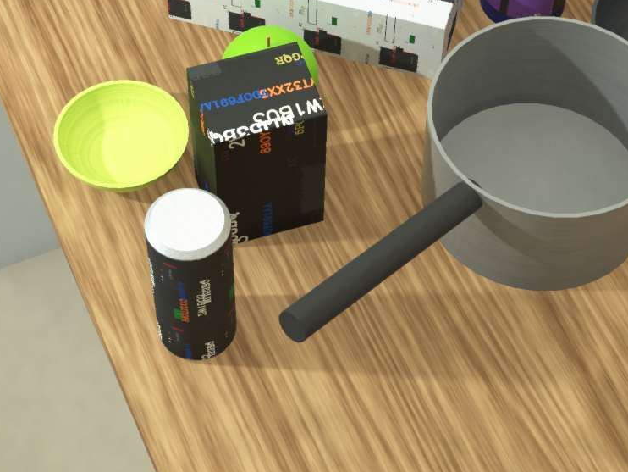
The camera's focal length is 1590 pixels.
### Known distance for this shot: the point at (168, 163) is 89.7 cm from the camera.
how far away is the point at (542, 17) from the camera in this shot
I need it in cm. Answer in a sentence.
The distance from the camera to the point at (542, 17) is 87.5 cm.

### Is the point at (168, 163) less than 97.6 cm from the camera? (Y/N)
Y

